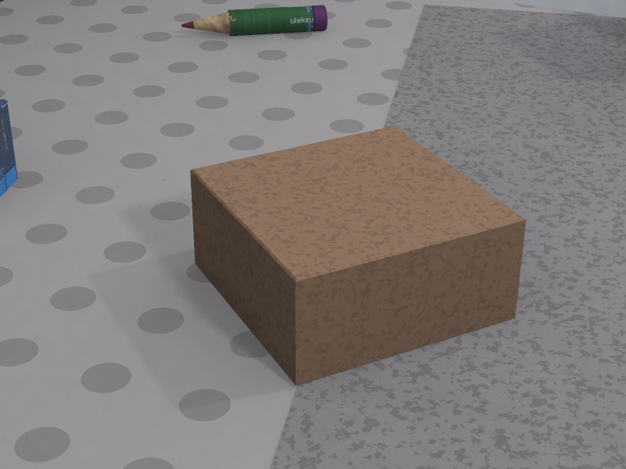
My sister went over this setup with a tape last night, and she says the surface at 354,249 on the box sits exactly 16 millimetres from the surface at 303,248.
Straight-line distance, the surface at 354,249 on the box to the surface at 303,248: 16 millimetres.
